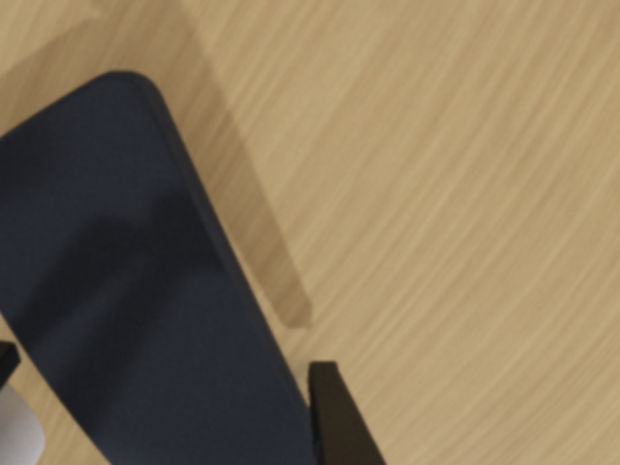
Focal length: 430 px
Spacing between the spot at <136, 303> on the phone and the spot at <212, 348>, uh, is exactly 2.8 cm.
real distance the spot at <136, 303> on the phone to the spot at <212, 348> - 2.8 cm.
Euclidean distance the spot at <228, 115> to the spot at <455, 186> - 7.2 cm.
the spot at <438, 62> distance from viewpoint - 11.8 cm.
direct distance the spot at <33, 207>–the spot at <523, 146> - 15.5 cm.
